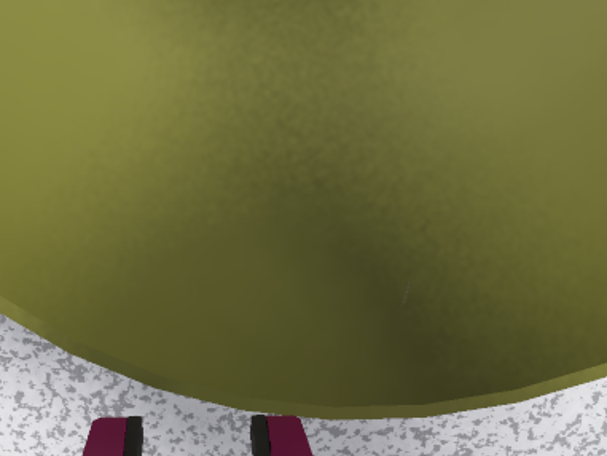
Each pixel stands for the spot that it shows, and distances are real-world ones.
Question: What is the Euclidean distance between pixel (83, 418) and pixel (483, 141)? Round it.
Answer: 12cm

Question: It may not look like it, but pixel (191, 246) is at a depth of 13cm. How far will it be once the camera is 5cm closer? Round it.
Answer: 8cm

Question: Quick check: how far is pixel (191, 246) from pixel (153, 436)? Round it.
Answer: 7cm

